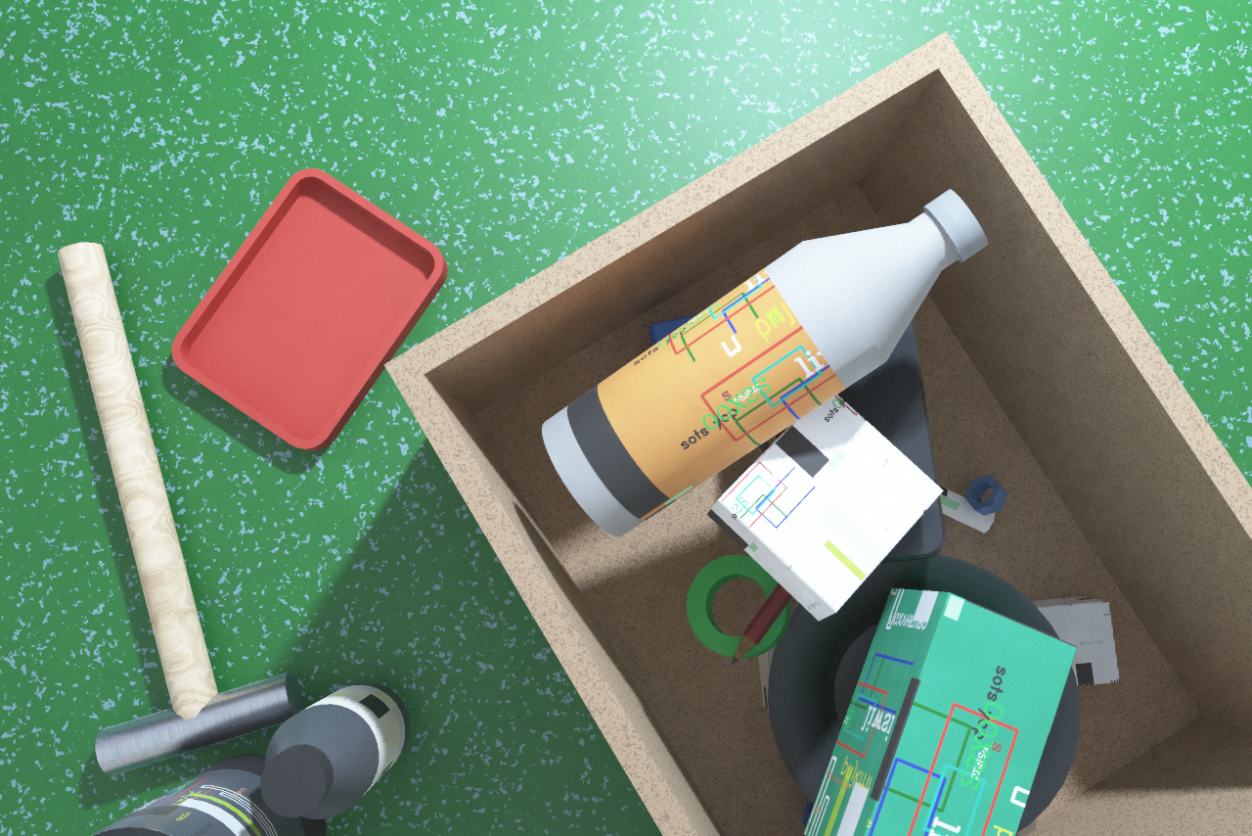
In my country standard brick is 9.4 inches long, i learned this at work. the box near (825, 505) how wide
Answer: Approx. 3.3 inches
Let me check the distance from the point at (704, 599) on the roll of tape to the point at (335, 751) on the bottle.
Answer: Approx. 7.7 inches
